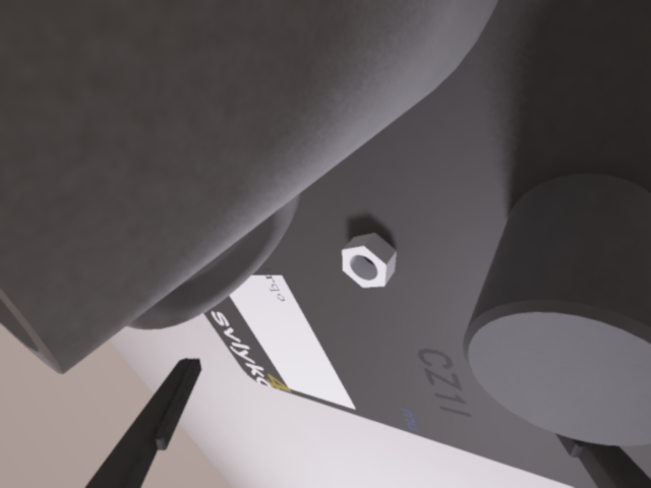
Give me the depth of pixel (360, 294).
16.5 centimeters.
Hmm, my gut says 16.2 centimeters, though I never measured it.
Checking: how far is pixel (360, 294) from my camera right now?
16.5 centimeters.
